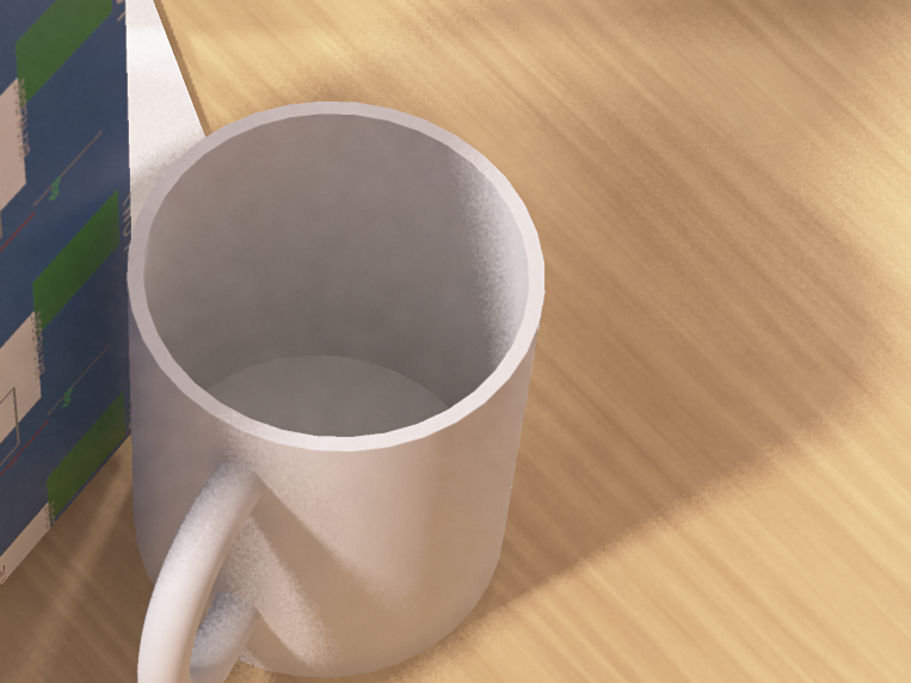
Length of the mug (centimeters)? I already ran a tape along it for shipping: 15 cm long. 15 cm.
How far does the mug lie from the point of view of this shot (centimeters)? ~89.9 cm.
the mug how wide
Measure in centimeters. ~9.5 cm.
